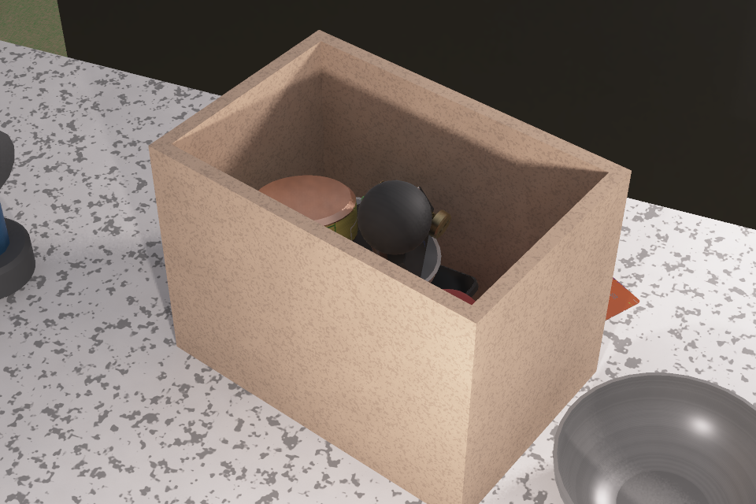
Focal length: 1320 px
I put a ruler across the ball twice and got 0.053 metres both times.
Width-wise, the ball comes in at 0.053 metres.
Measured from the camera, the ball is 0.936 metres away.
